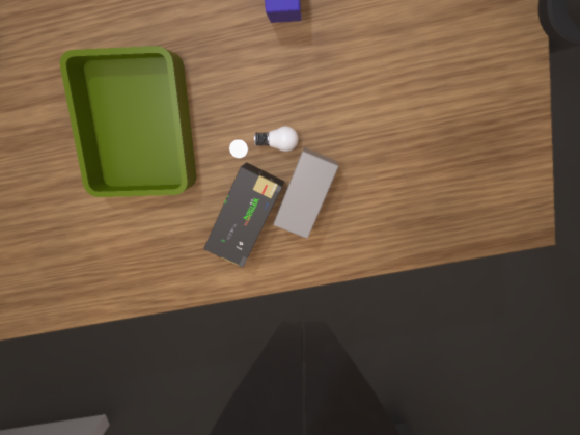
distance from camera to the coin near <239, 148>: 464 millimetres
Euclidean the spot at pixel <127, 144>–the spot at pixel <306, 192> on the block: 227 millimetres
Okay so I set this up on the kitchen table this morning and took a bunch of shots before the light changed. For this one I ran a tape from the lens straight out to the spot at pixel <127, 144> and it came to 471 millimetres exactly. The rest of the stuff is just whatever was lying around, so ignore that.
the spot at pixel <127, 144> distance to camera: 471 millimetres
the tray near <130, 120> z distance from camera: 463 millimetres
